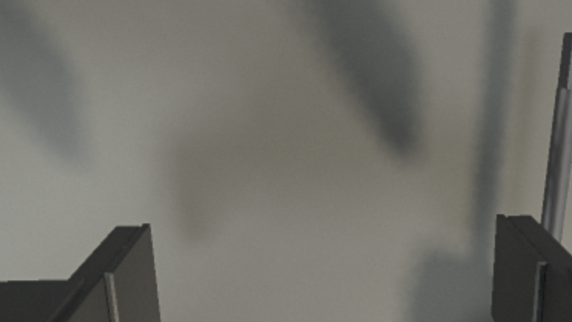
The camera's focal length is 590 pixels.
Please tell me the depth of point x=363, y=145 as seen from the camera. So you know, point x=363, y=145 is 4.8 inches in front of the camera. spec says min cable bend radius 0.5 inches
The depth is 4.8 inches.

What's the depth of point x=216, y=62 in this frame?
4.7 inches.

